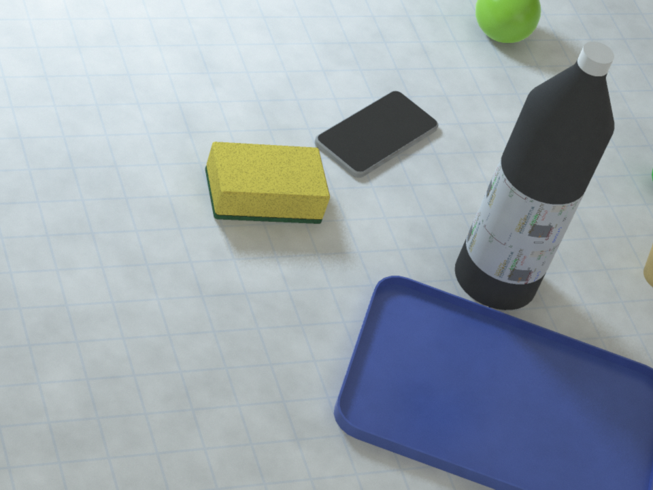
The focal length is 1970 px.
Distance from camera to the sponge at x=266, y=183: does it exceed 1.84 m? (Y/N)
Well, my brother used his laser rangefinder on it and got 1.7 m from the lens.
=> N
